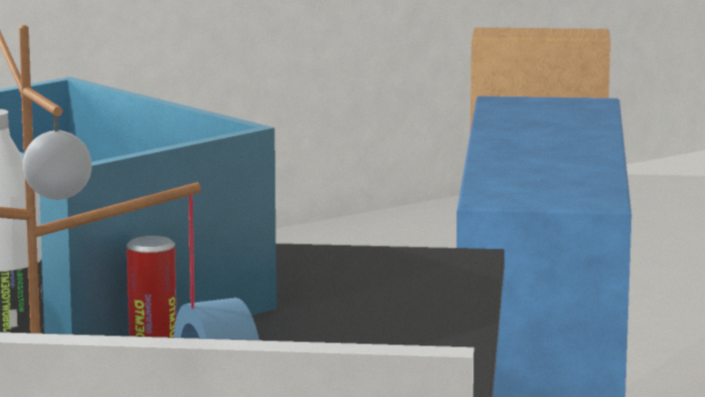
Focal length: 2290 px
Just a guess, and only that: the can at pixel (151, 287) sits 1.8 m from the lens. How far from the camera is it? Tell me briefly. Maybe 2.49 m.
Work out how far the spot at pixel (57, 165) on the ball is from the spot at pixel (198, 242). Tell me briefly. I'd say 0.76 m.
